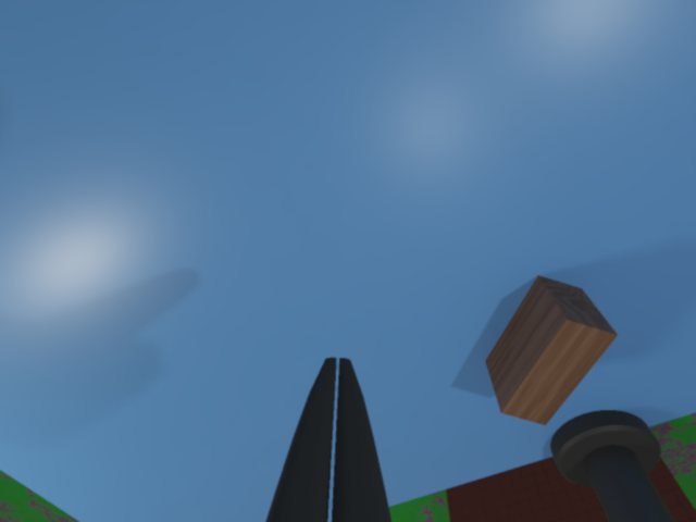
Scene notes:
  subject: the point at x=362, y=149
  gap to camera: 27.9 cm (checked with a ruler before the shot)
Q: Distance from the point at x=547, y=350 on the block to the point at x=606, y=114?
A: 15.7 cm
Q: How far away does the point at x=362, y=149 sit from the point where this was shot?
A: 27.9 cm
